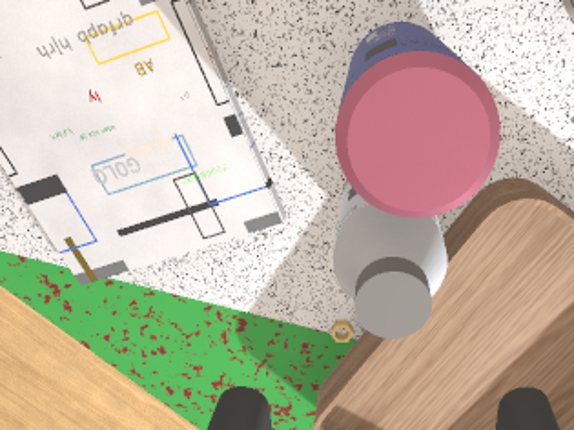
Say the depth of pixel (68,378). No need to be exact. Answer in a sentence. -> The depth of pixel (68,378) is 141 centimetres.
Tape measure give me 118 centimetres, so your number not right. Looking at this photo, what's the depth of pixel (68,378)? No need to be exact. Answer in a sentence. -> The camera depth at pixel (68,378) is 118 centimetres.
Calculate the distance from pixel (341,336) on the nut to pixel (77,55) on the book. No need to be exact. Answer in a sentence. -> The segment joining pixel (341,336) on the nut and pixel (77,55) on the book has a length of 17 centimetres.
